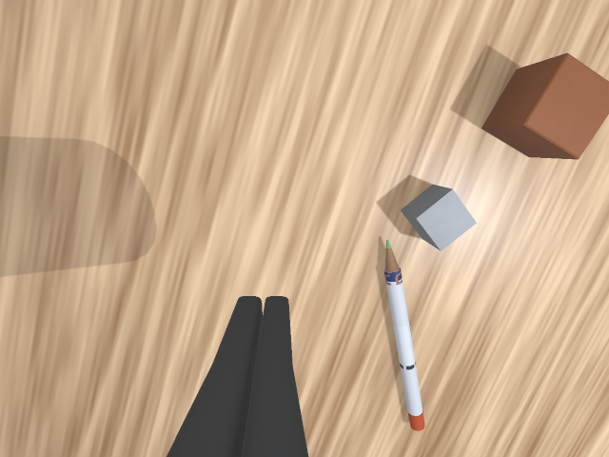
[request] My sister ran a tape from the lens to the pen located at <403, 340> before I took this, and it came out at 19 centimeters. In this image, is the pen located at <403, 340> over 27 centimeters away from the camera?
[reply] no
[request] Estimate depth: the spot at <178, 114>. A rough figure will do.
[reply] Depth: 16 centimeters.
